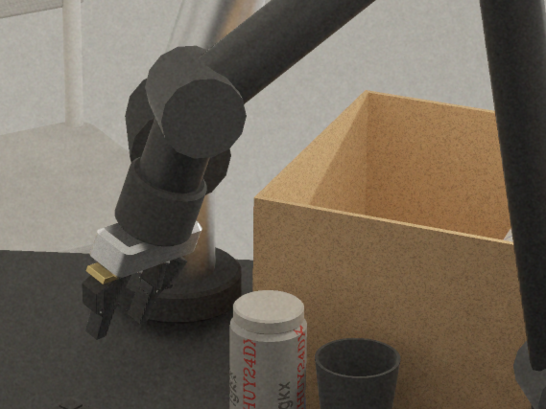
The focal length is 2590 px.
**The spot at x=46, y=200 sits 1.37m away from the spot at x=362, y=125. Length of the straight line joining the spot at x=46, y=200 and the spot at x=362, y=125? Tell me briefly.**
The spot at x=46, y=200 and the spot at x=362, y=125 are 1.37m apart.

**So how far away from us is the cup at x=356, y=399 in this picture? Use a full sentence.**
The camera sees the cup at x=356, y=399 at a depth of 2.96m.

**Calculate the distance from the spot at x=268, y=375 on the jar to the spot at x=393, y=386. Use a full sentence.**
A straight line from the spot at x=268, y=375 on the jar to the spot at x=393, y=386 would be 0.15m long.

